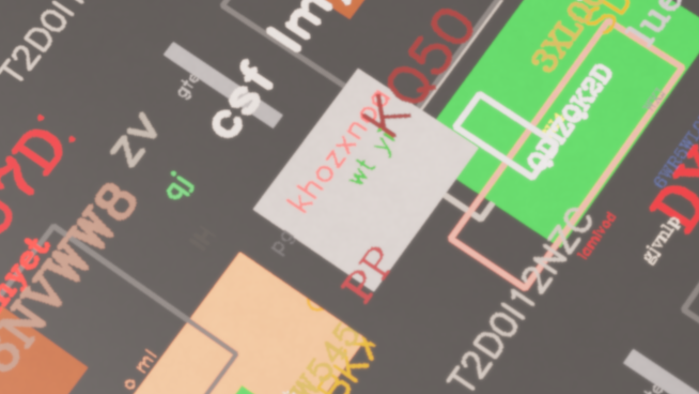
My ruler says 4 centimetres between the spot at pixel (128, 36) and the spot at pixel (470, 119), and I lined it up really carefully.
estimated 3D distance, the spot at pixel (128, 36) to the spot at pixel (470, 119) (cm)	4
